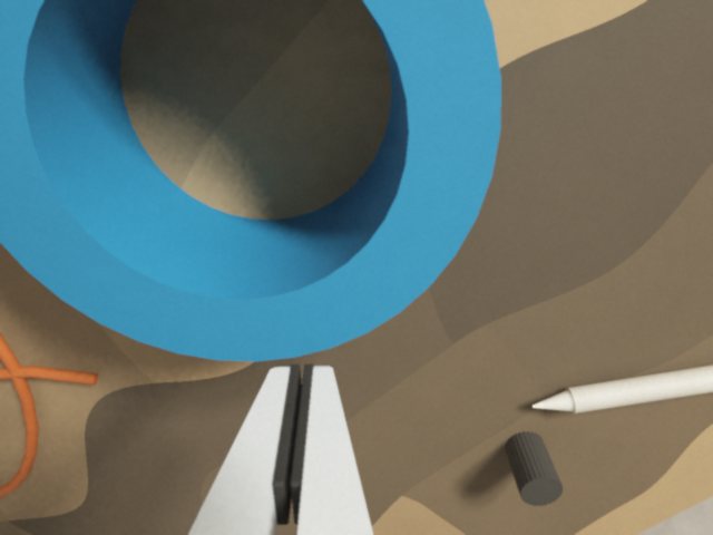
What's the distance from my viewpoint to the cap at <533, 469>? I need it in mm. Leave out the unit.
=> 195
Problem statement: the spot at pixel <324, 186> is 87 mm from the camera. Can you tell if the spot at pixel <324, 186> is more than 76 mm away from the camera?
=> yes
